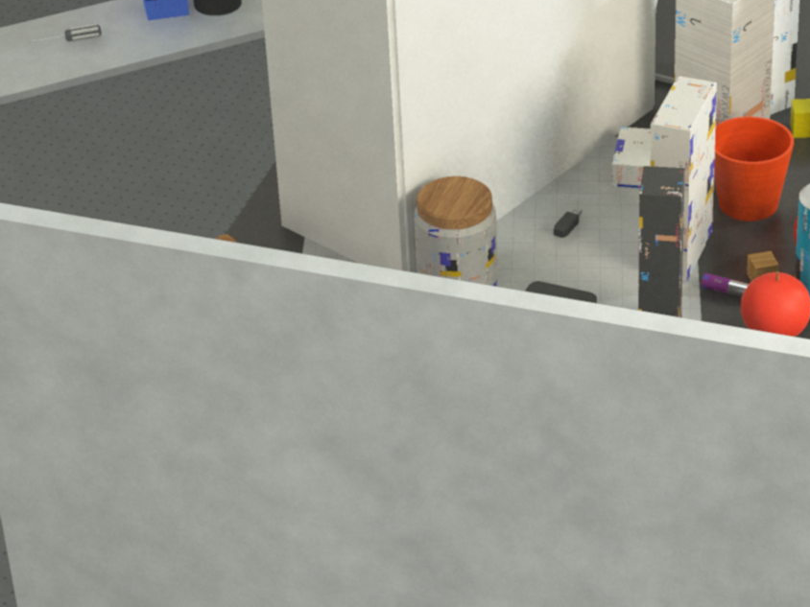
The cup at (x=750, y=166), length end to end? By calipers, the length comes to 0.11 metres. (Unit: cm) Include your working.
Actual span = 11.0 cm (your figure)
No estimate is needed, so the answer is 11.0 cm.
